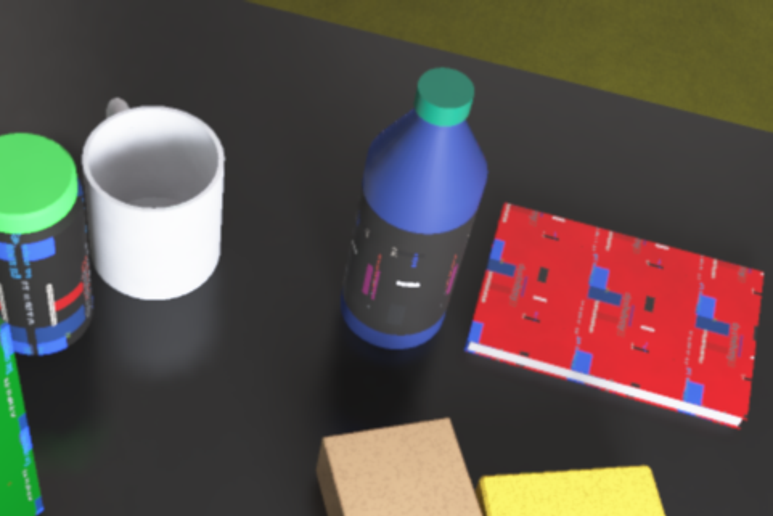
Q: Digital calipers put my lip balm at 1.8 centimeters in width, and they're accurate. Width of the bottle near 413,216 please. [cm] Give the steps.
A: Distance from the camera ≈ 73.3 cm
Edges: (360, 196), (472, 219)
Apparent span = √((472 − 360)² + (219 − 196)²) = 114 px
Focal length ≈ 1280 px
Real span = distance from the camera × apparent span / focal length = 73.3 × 114 / 1280 = 6.5 cm
